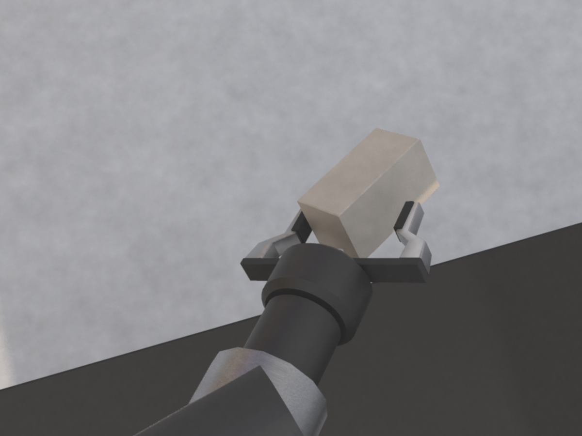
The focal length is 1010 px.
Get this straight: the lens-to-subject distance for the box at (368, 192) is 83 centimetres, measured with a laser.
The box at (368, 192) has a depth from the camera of 83 centimetres.
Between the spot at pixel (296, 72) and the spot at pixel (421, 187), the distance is 109 centimetres.
